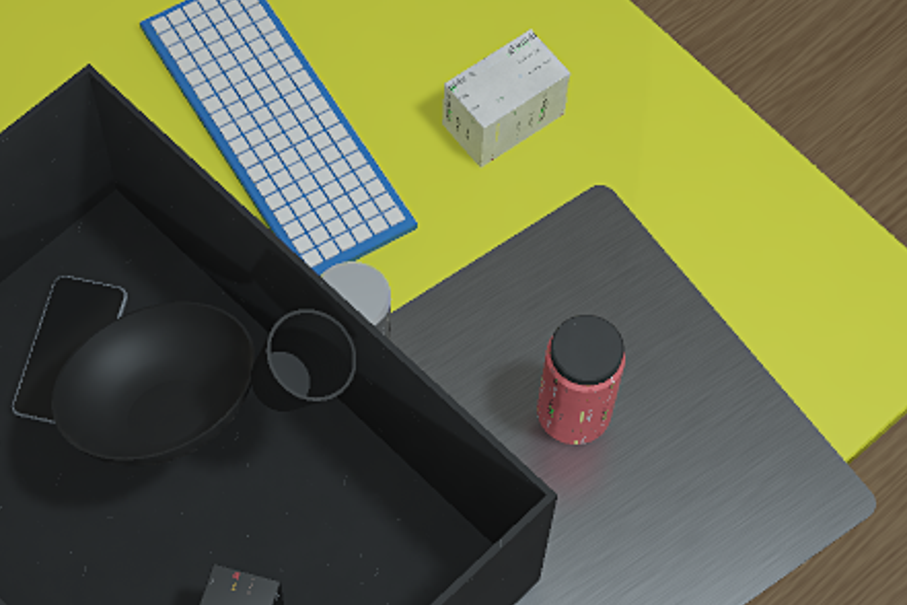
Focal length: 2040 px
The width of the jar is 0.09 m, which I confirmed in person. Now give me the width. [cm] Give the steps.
True size = 9.0 cm (as stated)
Answer: 9.0 cm
